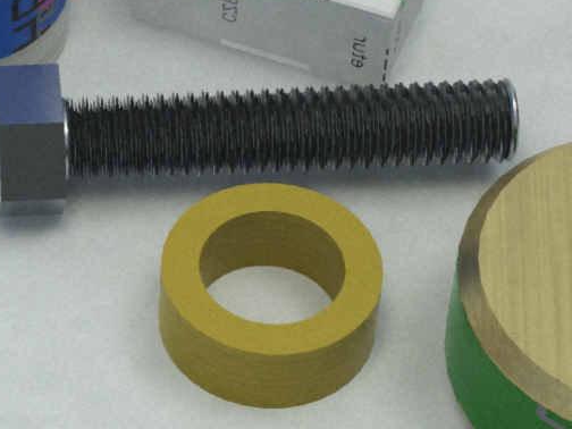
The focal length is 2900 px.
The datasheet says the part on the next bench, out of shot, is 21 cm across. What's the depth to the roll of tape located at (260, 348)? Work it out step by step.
Actual span: about 4.7 cm
Edge pixels: (160, 281), (379, 310)
Apparent span = sqrt((379 - 160)^2 + (310 - 281)^2) = 221 px
Distance = focal length * actual span / apparent span = 2900 * 4.7 / 221 = 61.7 cm
